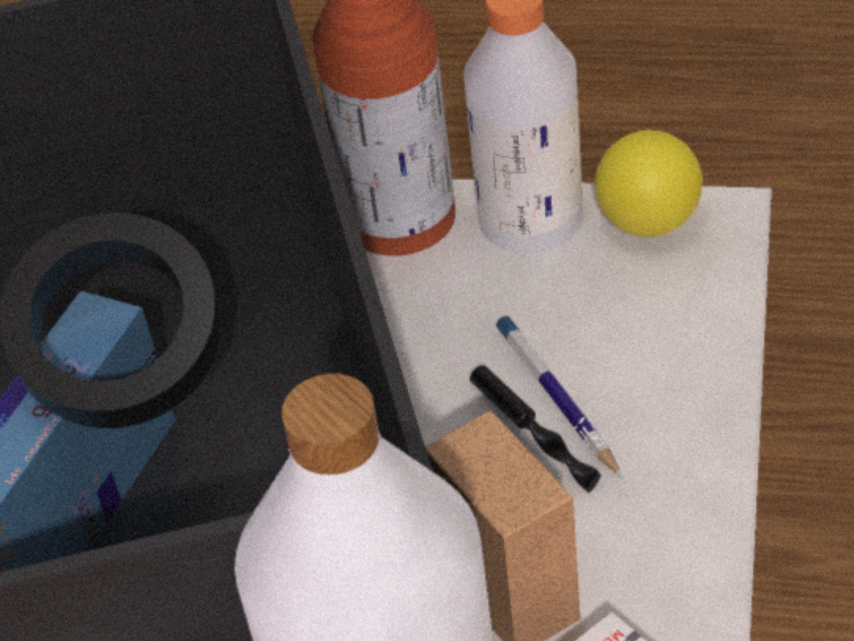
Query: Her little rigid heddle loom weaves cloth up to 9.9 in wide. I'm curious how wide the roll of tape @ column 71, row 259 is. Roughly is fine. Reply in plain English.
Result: Looks like 4 in.
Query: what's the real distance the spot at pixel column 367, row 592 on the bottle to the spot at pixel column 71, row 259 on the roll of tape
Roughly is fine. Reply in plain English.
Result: That's roughly 14 in.
